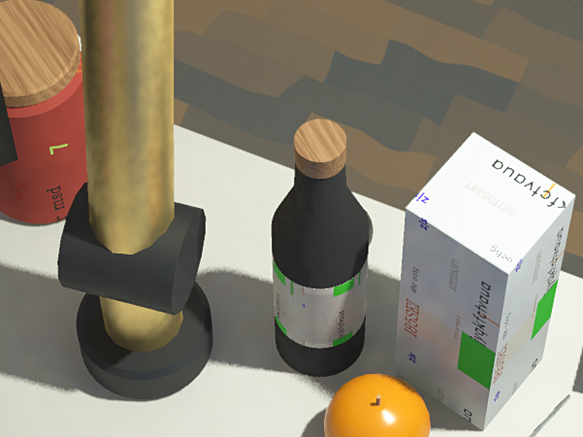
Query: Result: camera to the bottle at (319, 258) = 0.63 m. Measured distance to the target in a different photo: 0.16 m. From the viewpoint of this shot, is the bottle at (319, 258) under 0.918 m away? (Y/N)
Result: Y
